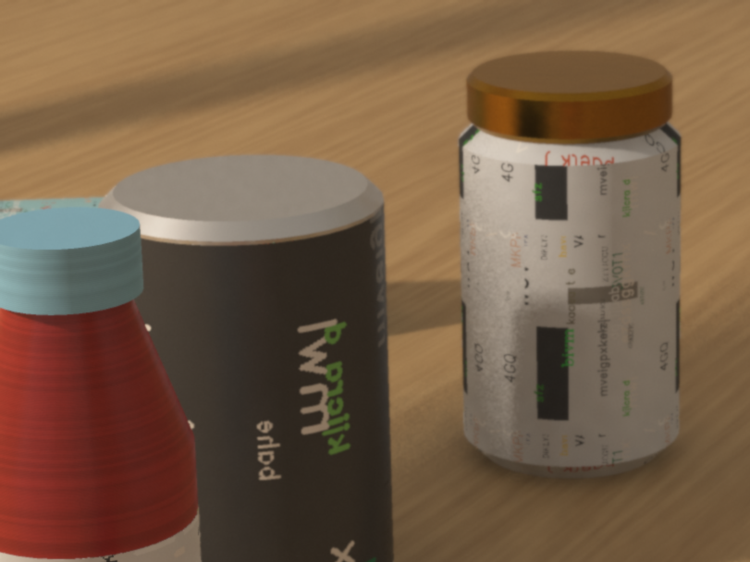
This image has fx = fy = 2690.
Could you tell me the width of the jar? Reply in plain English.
Somewhere near 6.4 centimetres.
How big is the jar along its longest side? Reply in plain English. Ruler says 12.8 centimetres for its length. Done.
It's 12.8 centimetres long.
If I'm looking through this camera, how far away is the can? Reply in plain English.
67.5 centimetres.
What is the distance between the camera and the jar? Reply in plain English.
Depth: 77.1 centimetres.
